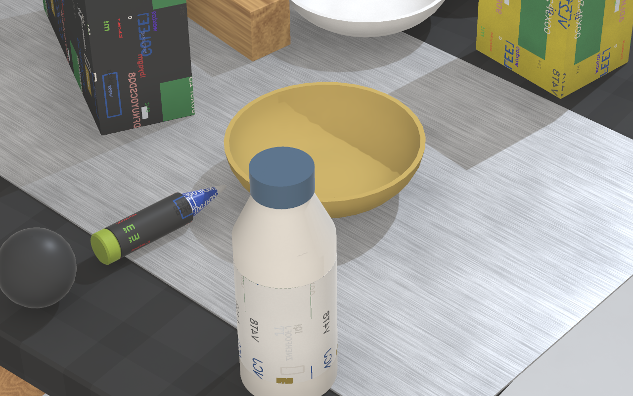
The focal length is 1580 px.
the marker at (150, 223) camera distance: 86.8 cm
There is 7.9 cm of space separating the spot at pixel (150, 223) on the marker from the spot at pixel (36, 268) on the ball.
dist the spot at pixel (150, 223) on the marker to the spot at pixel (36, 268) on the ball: 7.9 cm
